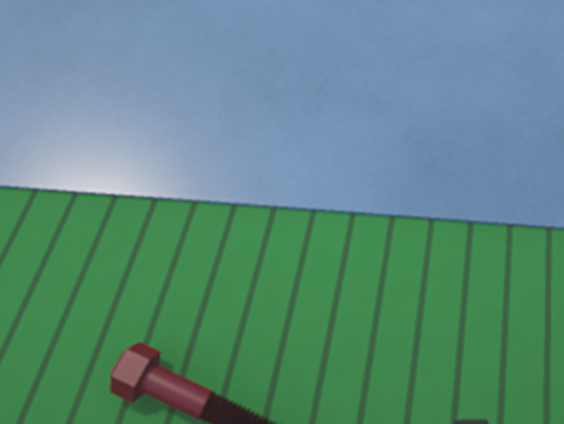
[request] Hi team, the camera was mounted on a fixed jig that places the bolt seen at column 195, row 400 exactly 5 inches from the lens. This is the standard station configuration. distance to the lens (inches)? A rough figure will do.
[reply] 5
